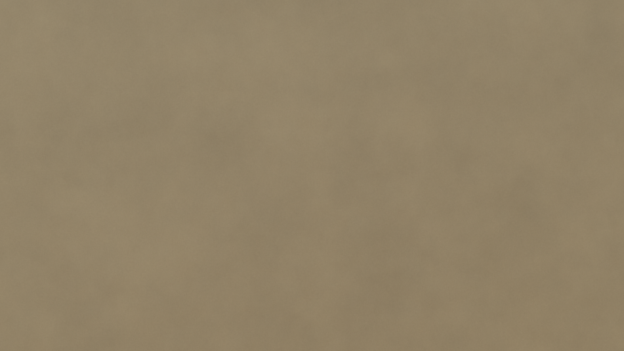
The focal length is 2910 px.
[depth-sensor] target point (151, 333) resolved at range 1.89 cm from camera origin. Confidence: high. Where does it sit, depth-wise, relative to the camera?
1.89 cm can't be right. It looks like about 1.89 m.
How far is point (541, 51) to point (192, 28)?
approx. 0.25 m
